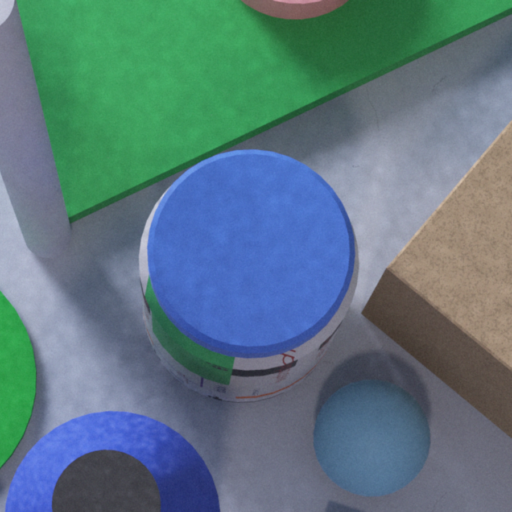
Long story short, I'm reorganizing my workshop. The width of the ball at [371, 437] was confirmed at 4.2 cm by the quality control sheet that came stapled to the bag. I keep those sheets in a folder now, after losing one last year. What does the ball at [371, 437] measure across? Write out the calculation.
Actual span = 4.2 cm (as stated)
Answer: 4.2 cm
